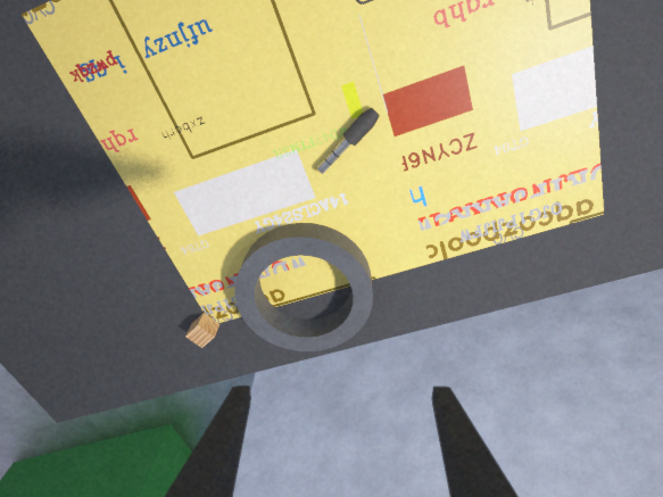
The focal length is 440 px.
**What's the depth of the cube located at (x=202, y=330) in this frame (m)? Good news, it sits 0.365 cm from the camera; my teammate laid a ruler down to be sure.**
Roughly 0.365 meters. The 0.365 cm figure must have the wrong number or unit.

